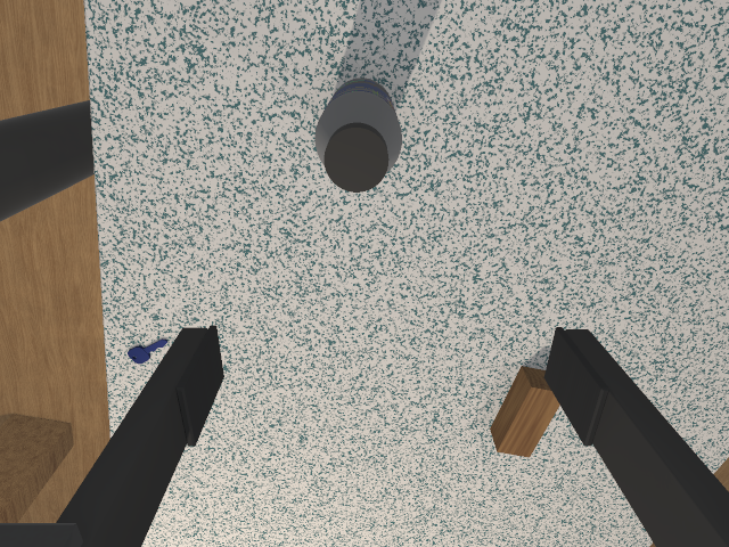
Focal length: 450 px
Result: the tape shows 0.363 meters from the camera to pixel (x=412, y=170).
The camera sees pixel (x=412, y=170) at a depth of 0.363 meters.
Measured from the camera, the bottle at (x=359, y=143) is 0.205 meters away.
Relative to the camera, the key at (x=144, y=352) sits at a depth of 0.45 meters.
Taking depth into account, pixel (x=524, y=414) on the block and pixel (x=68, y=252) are 1.317 meters apart.
